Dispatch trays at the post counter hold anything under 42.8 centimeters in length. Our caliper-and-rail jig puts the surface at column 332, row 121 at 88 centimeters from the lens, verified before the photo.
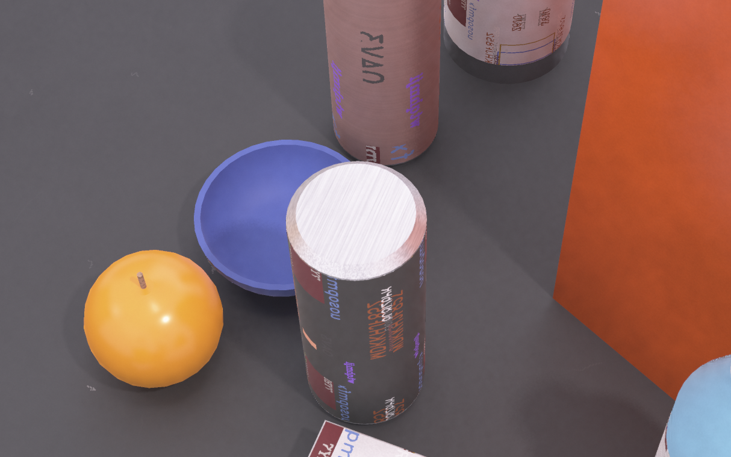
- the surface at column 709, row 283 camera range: 66.7 centimeters
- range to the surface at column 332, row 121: 88 centimeters
